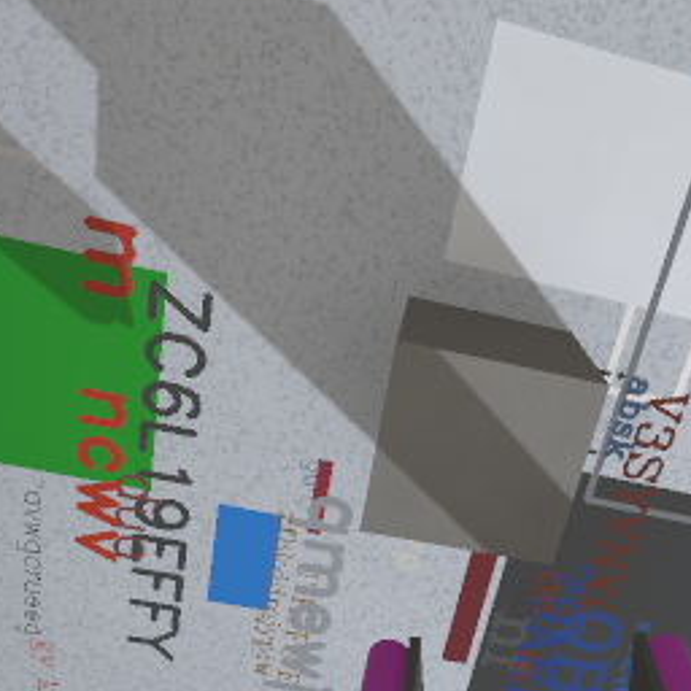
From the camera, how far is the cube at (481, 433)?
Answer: About 0.125 m.
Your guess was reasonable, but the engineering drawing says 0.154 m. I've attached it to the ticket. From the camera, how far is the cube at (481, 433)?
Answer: 0.154 m.
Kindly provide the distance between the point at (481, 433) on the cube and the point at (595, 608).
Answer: About 0.116 m.
